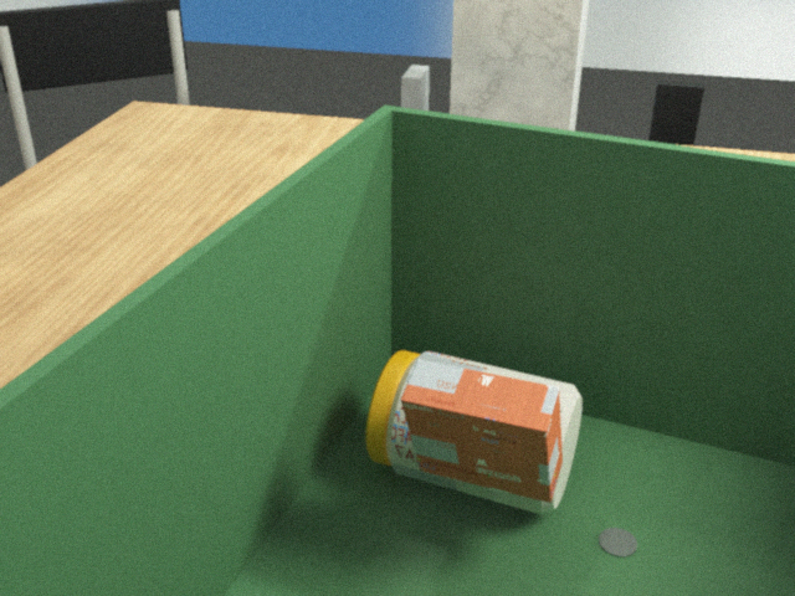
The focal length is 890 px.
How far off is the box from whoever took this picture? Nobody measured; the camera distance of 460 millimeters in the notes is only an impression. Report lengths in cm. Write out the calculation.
Physical size ≈ 8.8 cm
Edge pixels: (404, 415), (560, 446)
Size in pixels = √((560 - 404)² + (446 - 415)²) = 159 px
Depth = focal length × physical size / size in pixels = 890 × 8.8 / 159 = 49.3 cm
